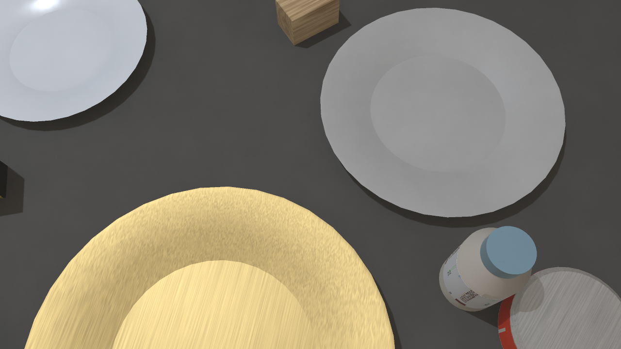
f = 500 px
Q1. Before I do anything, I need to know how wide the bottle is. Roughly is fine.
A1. It measures about 2 inches.

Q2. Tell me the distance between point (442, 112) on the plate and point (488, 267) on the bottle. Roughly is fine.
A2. Close to 7 inches.

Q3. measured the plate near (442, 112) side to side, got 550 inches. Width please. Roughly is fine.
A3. 550 inches can't be right. It looks like about 8 inches.

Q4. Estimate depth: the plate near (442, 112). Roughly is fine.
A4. The depth is 17 inches.

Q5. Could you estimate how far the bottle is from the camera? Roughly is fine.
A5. 12 inches or so.

